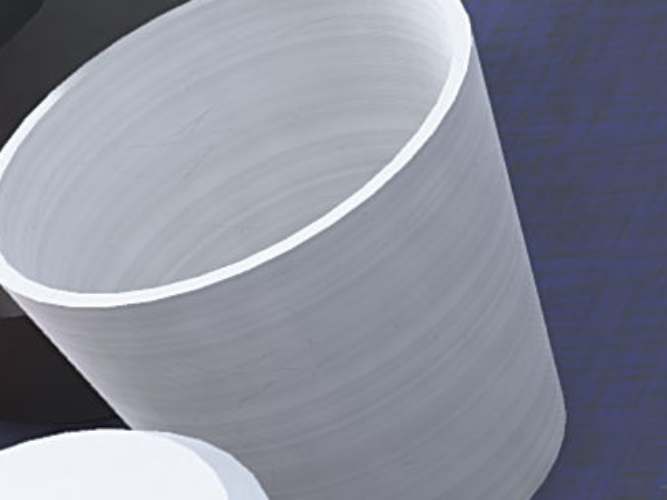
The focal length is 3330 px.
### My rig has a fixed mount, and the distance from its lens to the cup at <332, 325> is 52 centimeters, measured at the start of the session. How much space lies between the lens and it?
52 centimeters

